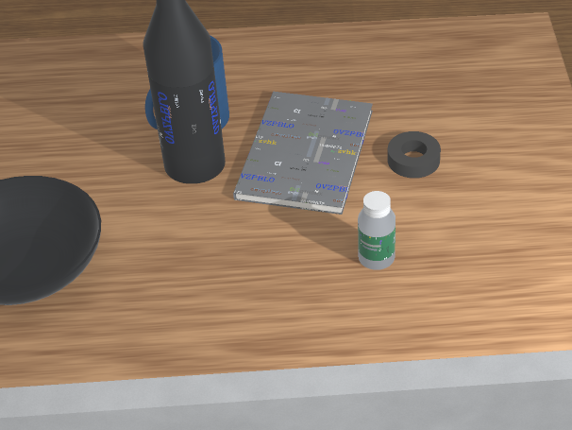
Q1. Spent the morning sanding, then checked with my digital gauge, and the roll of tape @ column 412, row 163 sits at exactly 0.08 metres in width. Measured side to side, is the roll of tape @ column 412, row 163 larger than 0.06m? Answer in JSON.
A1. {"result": true}

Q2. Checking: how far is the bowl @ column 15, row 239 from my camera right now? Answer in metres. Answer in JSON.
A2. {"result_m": 1.68}

